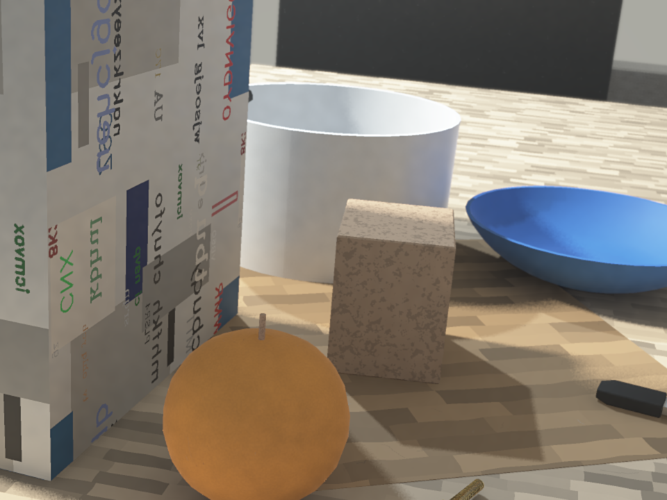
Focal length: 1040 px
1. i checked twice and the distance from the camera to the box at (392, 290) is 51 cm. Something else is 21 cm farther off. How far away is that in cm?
That would be 72 cm.
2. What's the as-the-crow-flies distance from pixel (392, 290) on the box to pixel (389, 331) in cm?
I get 2.2 cm.
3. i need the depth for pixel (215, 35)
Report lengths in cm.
49.4 cm.
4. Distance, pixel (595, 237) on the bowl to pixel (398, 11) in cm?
Straight line: 110.2 cm.
